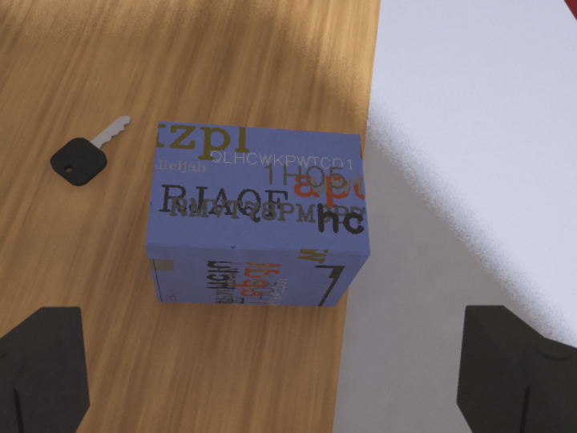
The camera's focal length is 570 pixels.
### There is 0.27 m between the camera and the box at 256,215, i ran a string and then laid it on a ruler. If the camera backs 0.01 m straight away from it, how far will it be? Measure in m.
0.28 m

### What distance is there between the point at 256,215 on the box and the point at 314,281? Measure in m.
0.055 m

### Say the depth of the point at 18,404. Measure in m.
0.101 m

